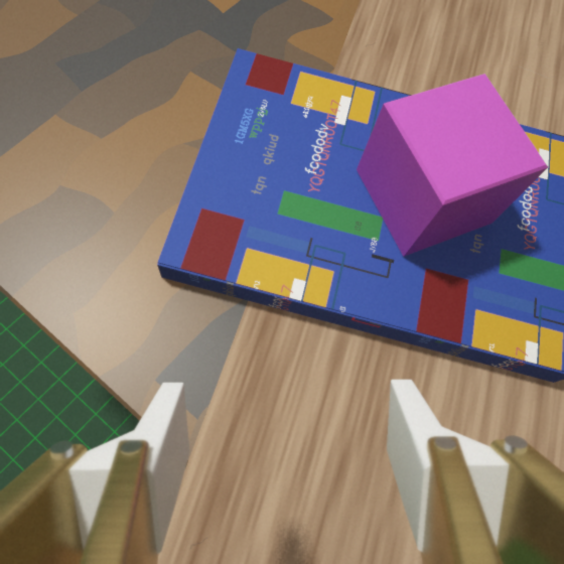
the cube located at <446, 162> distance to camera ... 23.7 cm
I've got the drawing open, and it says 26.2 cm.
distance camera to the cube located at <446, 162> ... 26.2 cm
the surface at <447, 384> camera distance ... 30.9 cm
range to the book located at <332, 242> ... 31.2 cm
